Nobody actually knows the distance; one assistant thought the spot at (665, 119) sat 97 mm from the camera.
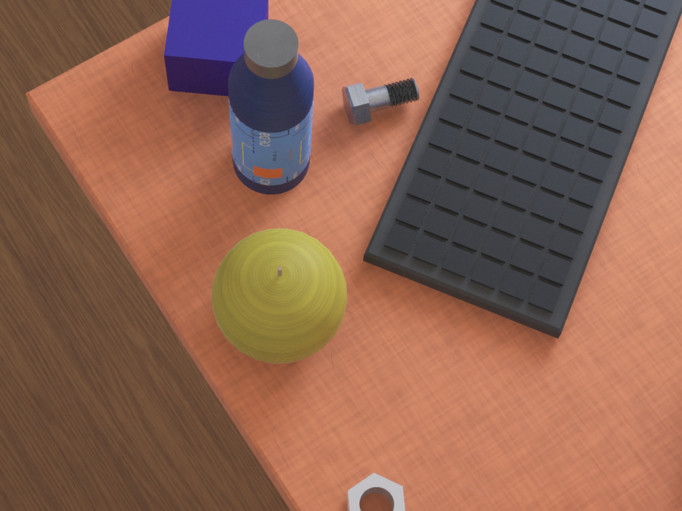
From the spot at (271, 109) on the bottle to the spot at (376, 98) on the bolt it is 128 mm.
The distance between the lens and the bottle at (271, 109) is 840 mm.
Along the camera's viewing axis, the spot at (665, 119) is 977 mm out.
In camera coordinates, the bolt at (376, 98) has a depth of 951 mm.
